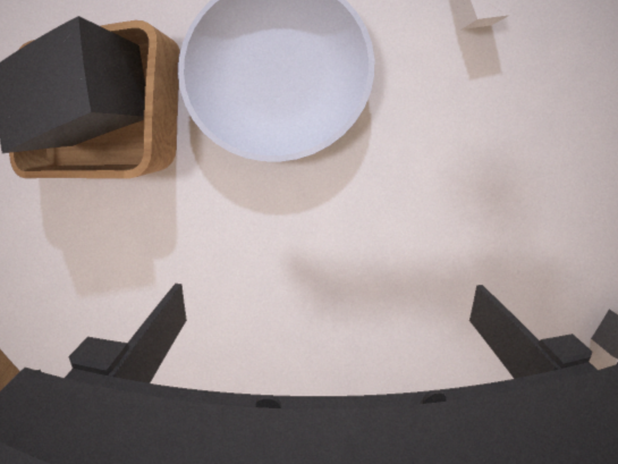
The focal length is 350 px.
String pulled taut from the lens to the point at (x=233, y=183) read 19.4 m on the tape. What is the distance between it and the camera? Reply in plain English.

I think there's been a mix-up: it looks like 19.4 centimetres, not 19.4 m.

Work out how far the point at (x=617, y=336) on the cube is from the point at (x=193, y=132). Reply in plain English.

Looks like 34.7 centimetres.

